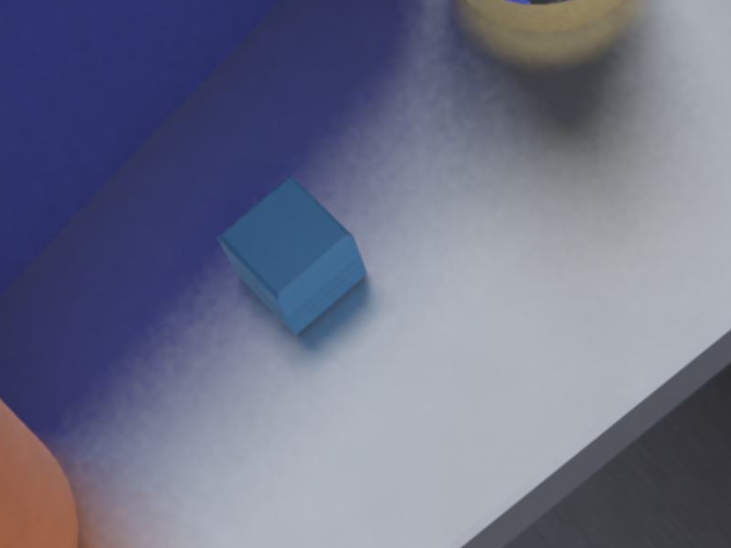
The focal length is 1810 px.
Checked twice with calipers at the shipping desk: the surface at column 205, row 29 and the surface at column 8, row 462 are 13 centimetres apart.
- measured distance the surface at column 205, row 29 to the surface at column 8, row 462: 13 centimetres.
